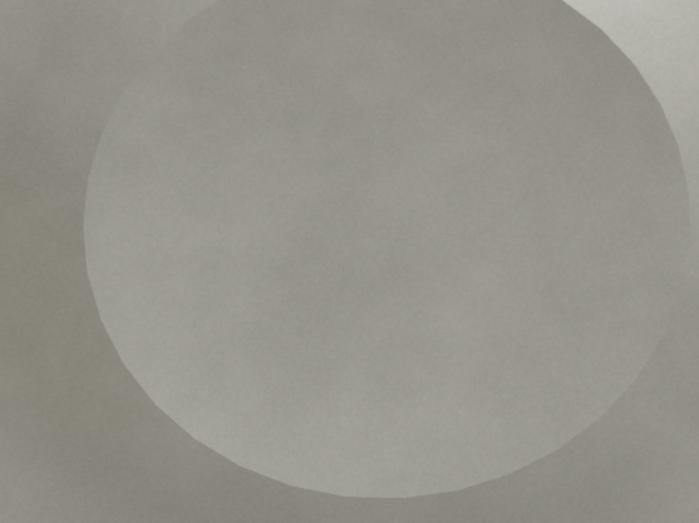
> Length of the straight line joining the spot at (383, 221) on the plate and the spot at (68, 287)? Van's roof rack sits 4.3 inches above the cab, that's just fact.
2.7 inches
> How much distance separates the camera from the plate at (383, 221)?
18.9 inches
